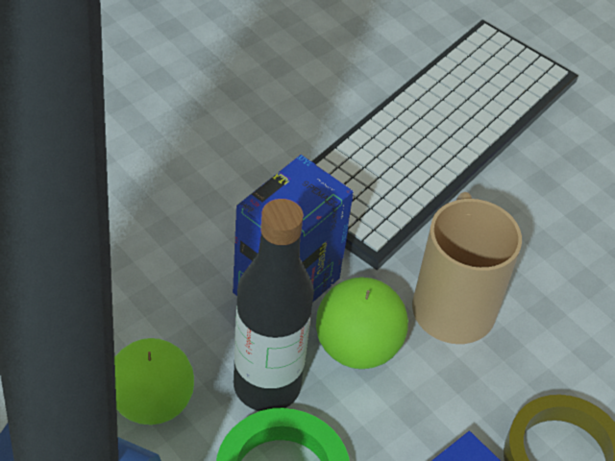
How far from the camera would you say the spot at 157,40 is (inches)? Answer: 51.5
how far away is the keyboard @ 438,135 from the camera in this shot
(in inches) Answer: 48.2
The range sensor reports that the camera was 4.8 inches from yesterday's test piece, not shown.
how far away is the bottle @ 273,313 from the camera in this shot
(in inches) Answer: 36
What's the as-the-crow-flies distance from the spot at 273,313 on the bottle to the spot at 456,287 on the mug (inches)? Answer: 7.4
